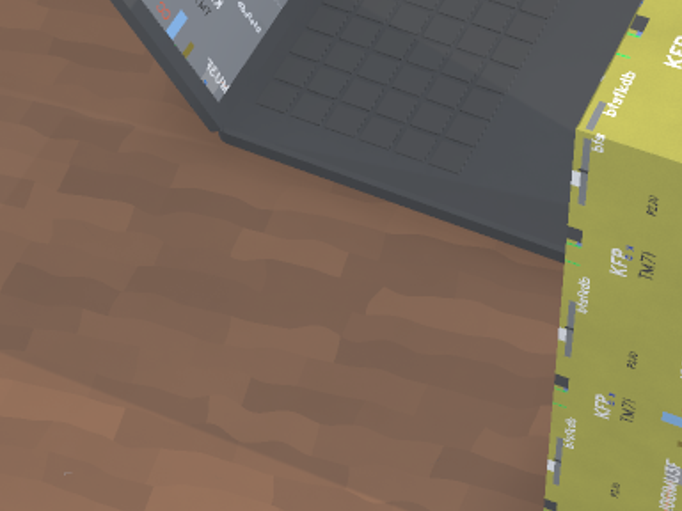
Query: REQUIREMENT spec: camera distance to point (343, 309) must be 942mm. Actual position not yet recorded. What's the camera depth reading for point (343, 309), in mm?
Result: About 1074 mm from the camera.
